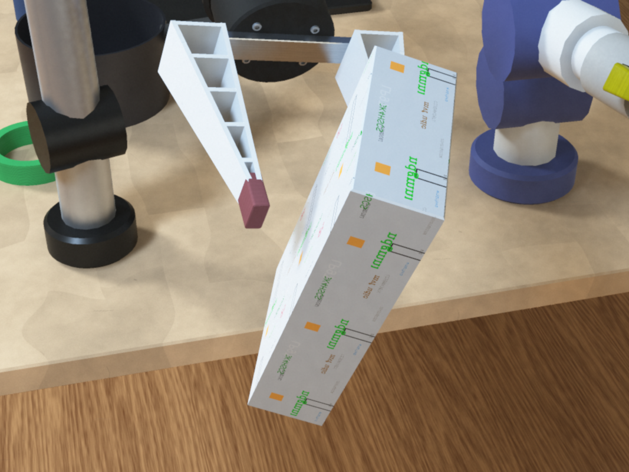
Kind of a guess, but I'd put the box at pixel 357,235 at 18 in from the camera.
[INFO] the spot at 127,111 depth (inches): 49.4
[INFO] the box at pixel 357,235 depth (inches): 18.2
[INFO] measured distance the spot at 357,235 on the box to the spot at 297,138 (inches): 31.2
